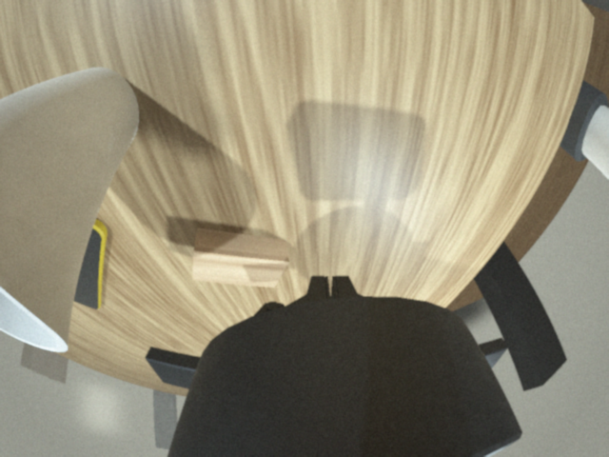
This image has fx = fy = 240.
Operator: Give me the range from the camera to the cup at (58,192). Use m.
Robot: 0.033 m
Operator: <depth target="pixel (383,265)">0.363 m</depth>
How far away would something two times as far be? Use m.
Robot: 0.726 m
